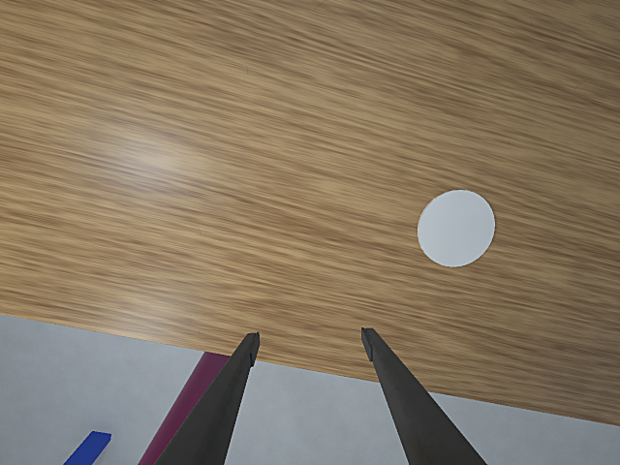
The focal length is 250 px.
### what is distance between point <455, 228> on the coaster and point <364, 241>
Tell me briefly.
Measured point to point, point <455, 228> on the coaster and point <364, 241> are 100 mm apart.

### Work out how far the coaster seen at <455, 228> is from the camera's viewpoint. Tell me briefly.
The coaster seen at <455, 228> is at a depth of 274 mm.

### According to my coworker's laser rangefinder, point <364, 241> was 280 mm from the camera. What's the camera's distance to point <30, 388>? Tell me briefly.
Point <30, 388> is at a depth of 1185 mm.

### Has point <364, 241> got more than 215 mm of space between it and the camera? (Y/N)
Y.

